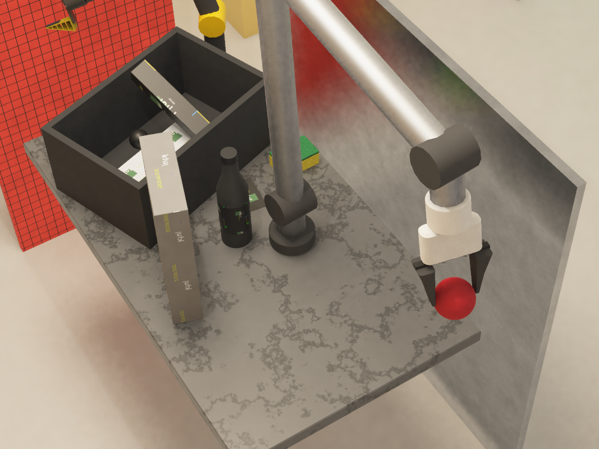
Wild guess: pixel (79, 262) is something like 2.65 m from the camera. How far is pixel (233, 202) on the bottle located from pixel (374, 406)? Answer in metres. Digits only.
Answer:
0.86
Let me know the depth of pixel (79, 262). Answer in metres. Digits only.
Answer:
3.1
